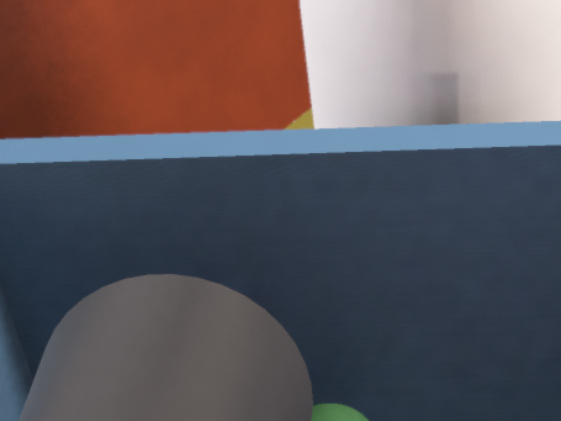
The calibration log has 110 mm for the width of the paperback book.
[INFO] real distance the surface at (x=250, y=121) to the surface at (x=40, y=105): 194 mm.
